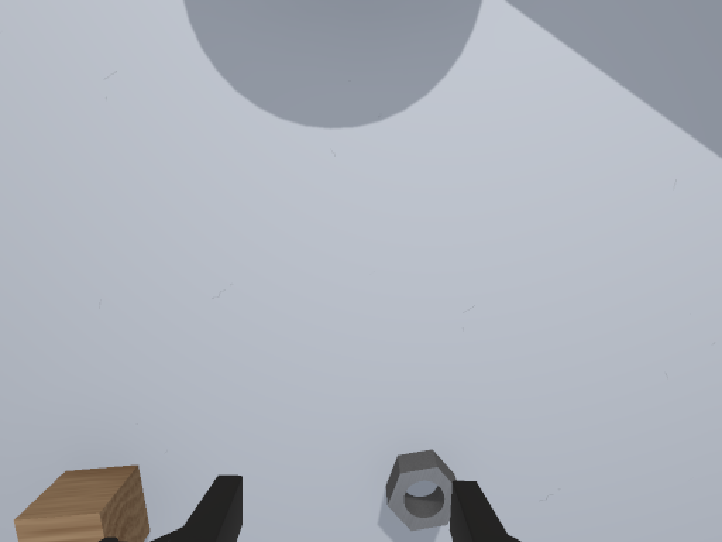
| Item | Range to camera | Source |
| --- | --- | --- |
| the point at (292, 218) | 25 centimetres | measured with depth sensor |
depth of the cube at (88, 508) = 24 centimetres.
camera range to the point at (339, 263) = 25 centimetres.
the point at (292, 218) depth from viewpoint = 25 centimetres.
